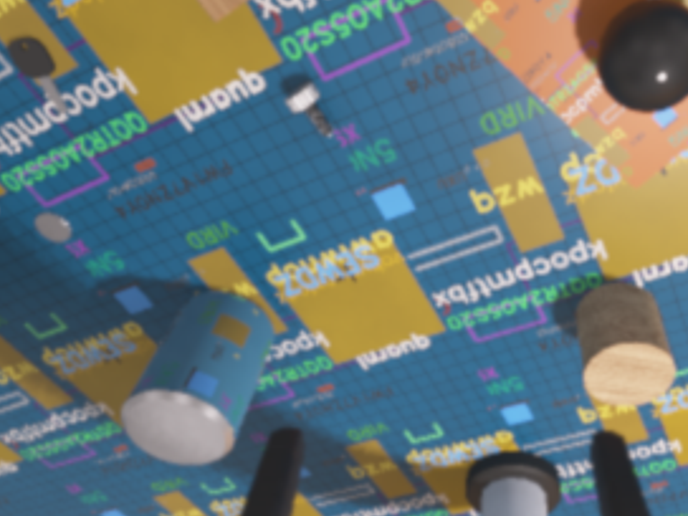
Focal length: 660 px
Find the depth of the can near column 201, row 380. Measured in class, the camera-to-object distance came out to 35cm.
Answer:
That's 35cm.
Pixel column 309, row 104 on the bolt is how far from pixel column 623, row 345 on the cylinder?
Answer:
It comes to 19.2cm.
